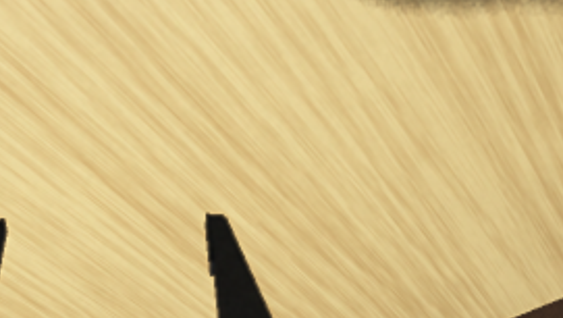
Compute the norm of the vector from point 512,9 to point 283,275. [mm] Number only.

212

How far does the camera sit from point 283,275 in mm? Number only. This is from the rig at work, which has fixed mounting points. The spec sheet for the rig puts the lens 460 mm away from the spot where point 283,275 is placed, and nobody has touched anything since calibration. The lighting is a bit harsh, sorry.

460

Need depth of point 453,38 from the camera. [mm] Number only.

354

